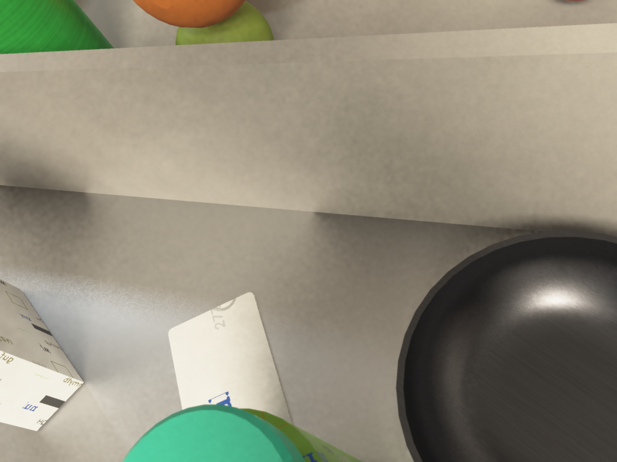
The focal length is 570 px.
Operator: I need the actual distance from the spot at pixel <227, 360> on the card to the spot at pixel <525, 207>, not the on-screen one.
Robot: about 16.7 cm
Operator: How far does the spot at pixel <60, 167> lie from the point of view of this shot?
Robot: about 37.2 cm
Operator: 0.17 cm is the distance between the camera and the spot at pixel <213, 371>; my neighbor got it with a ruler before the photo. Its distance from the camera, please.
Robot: Roughly 30.1 cm. The 0.17 cm figure must have the wrong number or unit.
